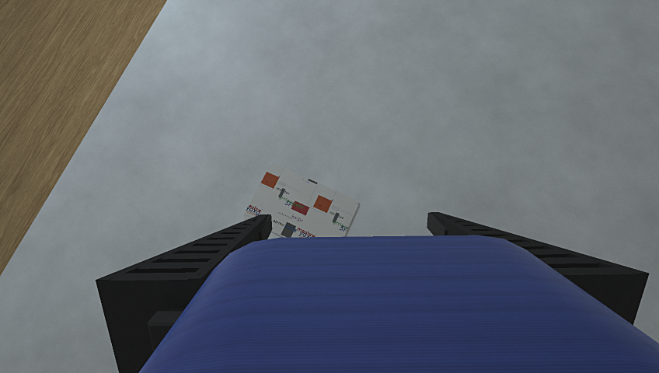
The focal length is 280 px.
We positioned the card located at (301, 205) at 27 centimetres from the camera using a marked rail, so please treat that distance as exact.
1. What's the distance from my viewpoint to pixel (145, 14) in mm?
1358
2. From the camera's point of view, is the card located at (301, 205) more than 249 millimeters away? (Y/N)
Y
